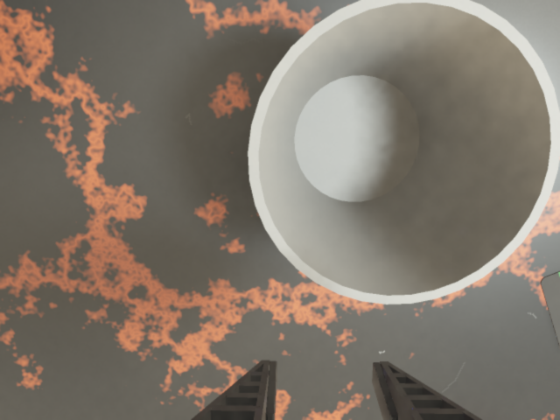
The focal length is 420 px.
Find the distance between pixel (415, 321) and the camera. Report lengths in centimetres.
22
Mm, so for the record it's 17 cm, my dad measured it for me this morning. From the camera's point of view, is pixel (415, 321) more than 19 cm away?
nope
